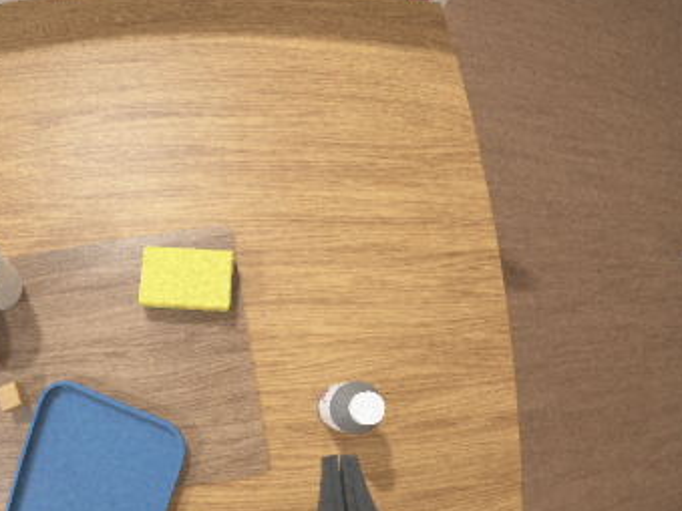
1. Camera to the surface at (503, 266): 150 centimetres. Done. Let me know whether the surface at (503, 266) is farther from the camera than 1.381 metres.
Yep
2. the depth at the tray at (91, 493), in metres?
Approximately 0.481 metres
